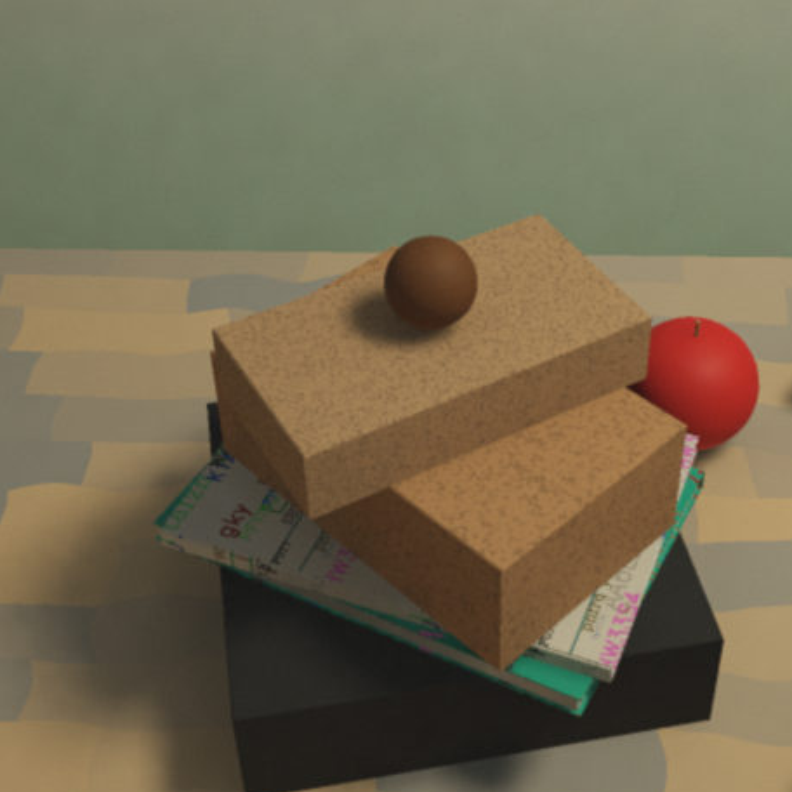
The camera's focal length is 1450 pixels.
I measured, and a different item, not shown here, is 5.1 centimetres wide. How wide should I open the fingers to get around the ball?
3.8 centimetres
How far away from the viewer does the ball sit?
59.4 centimetres
